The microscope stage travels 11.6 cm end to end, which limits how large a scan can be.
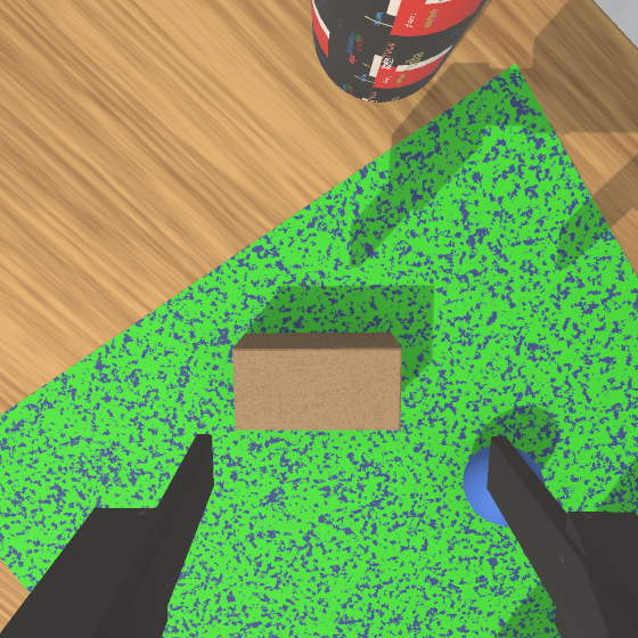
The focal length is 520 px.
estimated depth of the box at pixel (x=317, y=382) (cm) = 23.7
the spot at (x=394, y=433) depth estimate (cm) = 28.2
